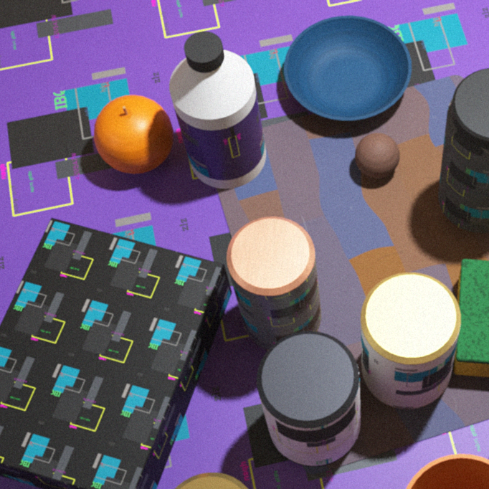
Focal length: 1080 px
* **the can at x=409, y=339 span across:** 0.07 m
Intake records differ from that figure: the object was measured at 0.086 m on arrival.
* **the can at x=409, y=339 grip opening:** 0.086 m
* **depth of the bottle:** 1.066 m
